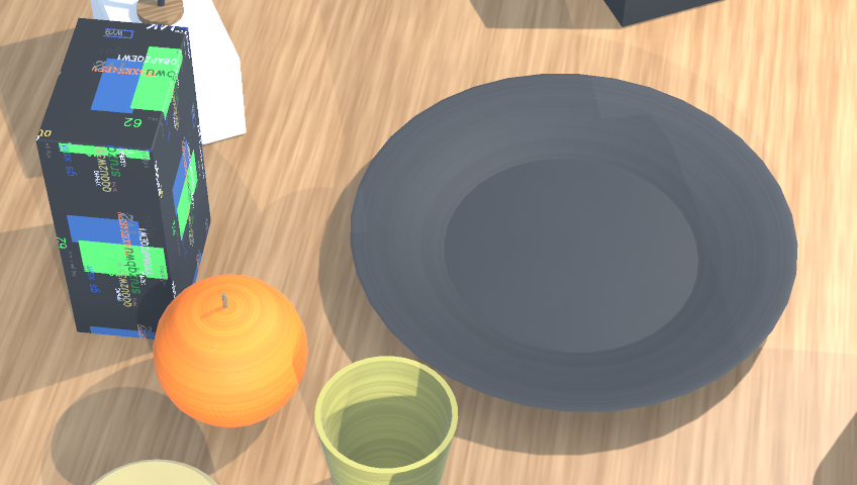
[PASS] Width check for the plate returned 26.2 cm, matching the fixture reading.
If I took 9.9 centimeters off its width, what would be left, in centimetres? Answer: 16.3
